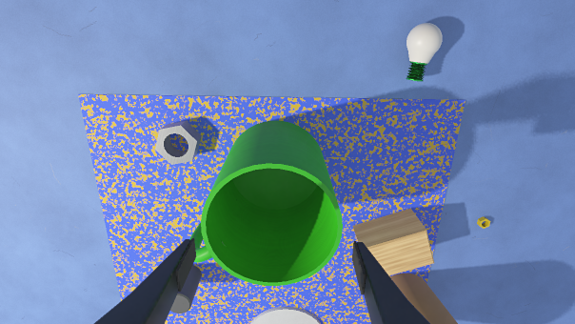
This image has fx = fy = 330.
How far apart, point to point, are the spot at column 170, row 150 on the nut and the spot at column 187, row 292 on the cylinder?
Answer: 13.4 cm or so.
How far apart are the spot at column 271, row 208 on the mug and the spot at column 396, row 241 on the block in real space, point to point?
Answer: roughly 11.6 cm
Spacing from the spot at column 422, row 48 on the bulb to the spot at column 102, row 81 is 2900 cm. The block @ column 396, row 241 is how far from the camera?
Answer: The camera is 28.7 cm from the block @ column 396, row 241.
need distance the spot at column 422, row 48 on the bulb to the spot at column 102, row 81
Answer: 2900 cm can't be right. It looks like about 25.8 cm.
